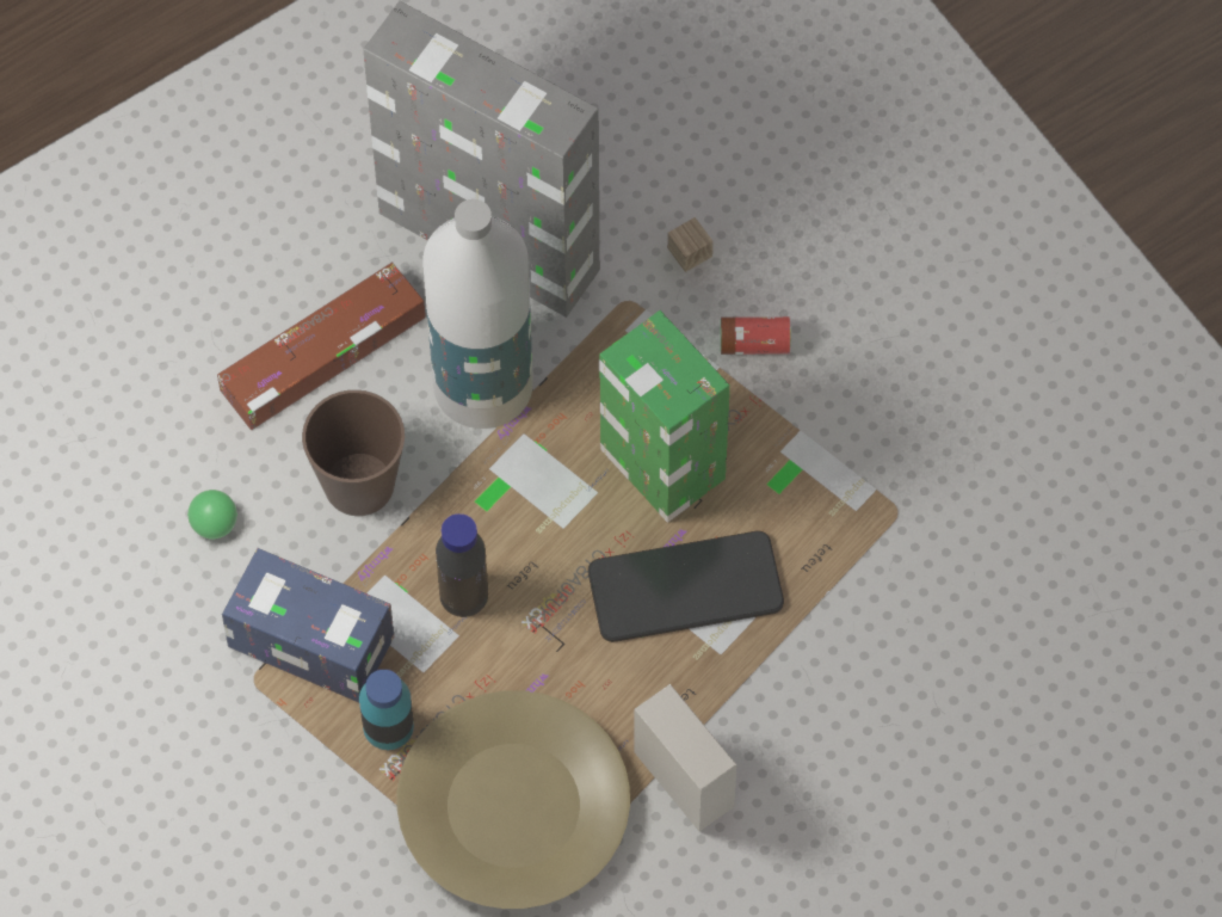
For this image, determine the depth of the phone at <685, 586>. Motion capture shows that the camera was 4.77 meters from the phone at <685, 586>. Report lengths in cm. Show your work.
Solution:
Depth = 477.0 cm (as stated)
There's nothing to calculate: the depth is 477.0 cm.
